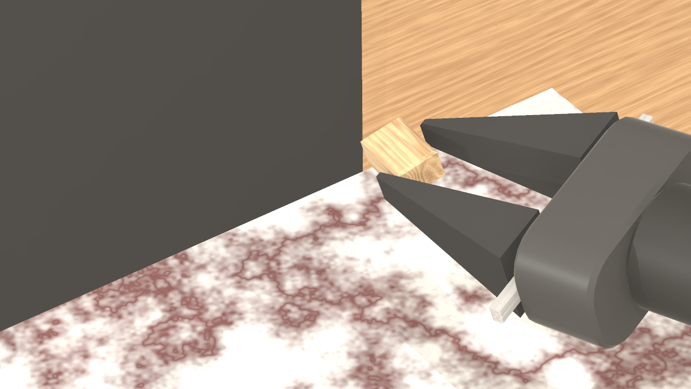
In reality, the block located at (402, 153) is 2.4 cm wide.
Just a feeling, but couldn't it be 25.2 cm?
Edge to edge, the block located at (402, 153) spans 2.4 cm.
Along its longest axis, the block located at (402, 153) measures 3.7 cm.
